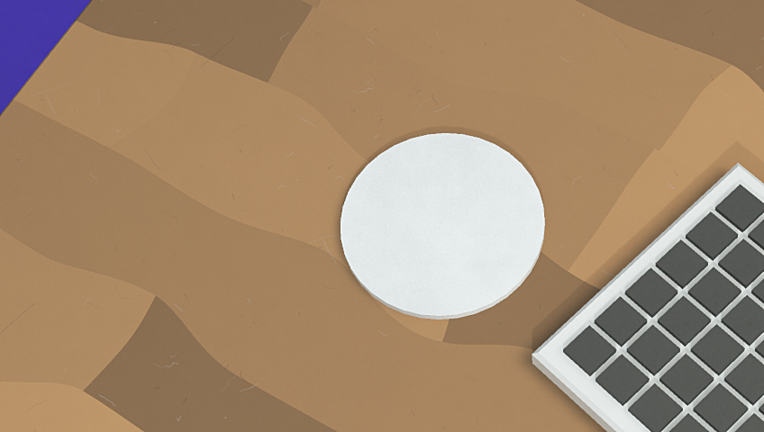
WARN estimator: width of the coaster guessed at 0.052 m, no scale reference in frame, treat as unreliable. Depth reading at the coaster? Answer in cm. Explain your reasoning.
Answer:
True size ≈ 9.2 cm
Endpoints: (341, 226), (544, 226)
Size in the image = 544 - 341 = 203 px
Focal length ≈ 1830 px
Depth = focal length × true size / size in the image = 1830 × 9.2 / 203 = 82.9 cm
